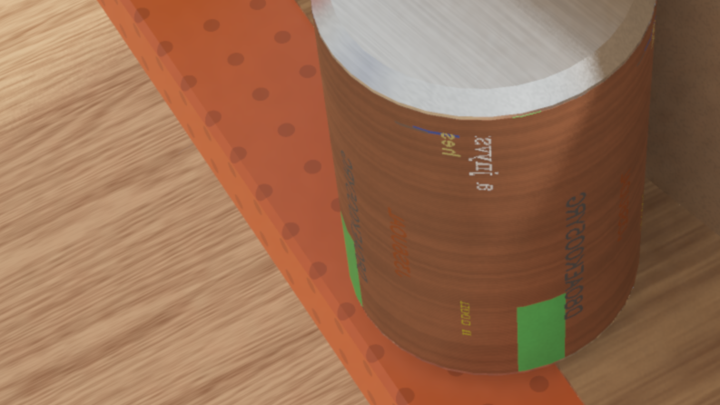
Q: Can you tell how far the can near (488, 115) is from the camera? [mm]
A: 405 mm
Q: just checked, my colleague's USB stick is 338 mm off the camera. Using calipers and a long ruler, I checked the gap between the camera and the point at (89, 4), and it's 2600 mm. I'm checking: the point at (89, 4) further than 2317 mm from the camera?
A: yep
